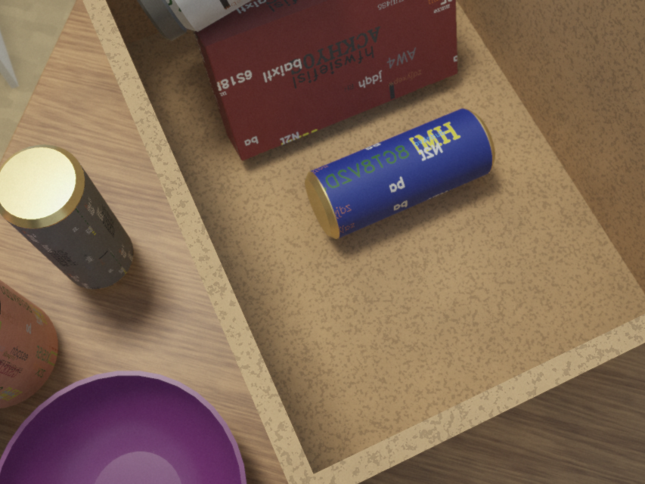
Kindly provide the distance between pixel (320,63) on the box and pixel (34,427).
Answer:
approx. 312 millimetres
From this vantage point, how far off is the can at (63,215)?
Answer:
approx. 399 millimetres
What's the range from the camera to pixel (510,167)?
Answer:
approx. 558 millimetres
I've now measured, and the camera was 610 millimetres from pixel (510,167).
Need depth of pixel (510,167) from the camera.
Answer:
610 millimetres
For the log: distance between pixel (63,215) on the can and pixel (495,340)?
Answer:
approx. 335 millimetres
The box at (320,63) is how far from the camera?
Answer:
approx. 557 millimetres
